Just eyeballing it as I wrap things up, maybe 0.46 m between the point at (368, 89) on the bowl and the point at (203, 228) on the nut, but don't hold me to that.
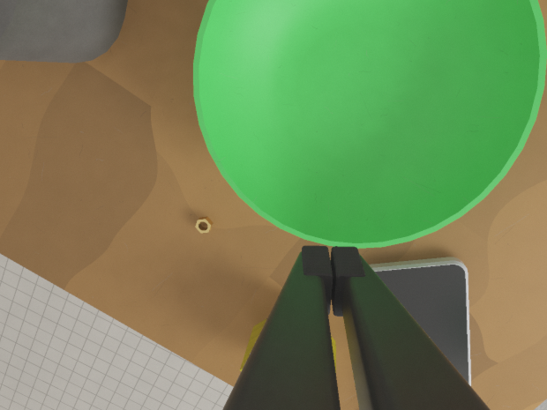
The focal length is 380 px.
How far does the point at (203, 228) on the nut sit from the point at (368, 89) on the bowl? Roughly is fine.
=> 0.14 m
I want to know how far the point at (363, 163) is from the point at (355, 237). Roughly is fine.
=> 0.05 m
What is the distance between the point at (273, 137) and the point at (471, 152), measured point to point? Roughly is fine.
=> 0.11 m
